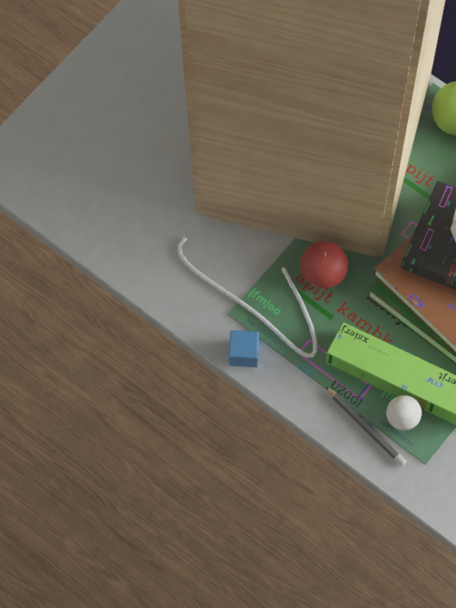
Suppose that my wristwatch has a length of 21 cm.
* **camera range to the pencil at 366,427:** 194 cm.
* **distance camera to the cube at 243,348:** 196 cm.
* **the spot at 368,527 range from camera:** 287 cm.
